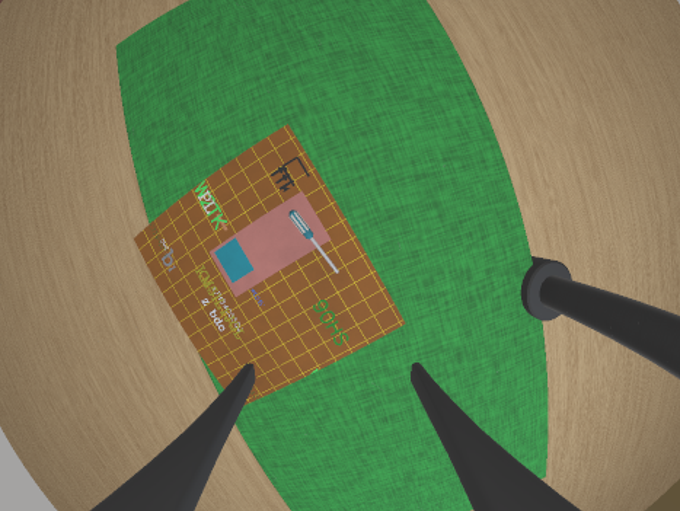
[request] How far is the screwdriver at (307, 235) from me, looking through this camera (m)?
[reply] 0.38 meters
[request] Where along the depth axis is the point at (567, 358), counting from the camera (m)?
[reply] 1.36 meters
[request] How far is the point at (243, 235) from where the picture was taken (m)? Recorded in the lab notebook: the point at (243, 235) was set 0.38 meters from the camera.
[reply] 0.38 meters
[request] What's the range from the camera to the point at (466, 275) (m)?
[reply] 0.38 meters
